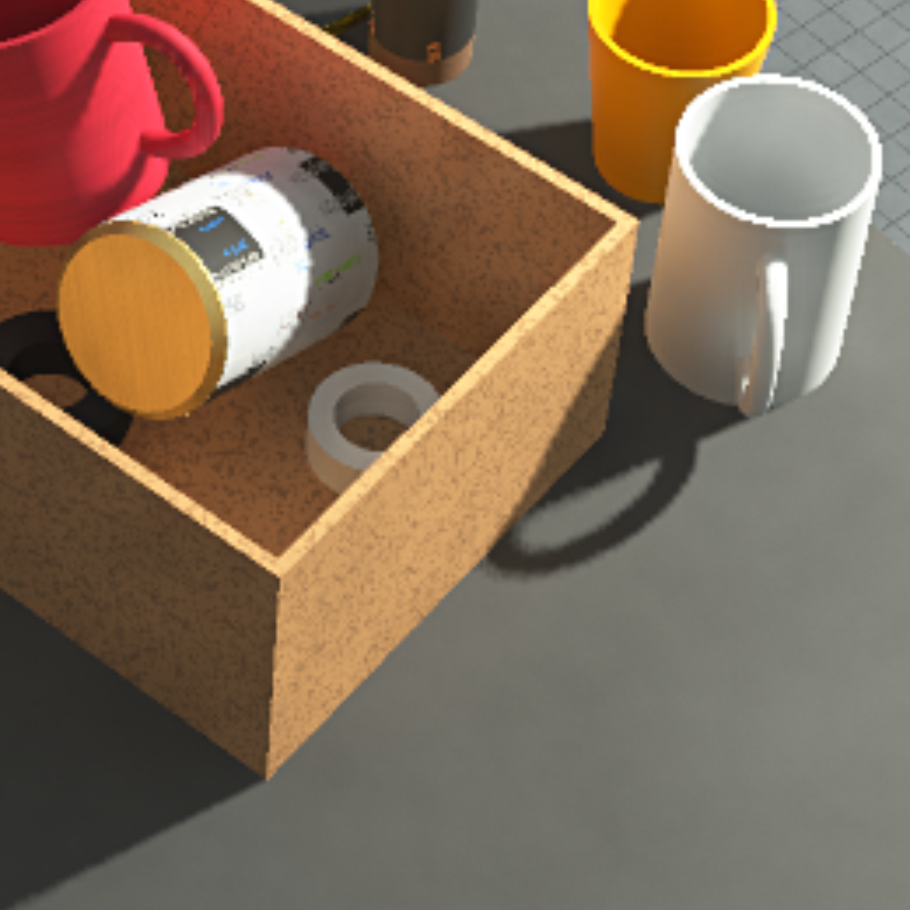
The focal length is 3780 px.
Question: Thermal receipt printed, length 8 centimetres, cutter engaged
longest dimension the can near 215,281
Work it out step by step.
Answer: Depth ≈ 137.4 cm
Edge pixels: (71, 355), (366, 208)
Size in pixels = sqrt((366 - 71)^2 + (355 - 208)^2) = 330 px
Actual size = depth * size in pixels / focal length = 137.4 * 330 / 3780 = 12.0 cm
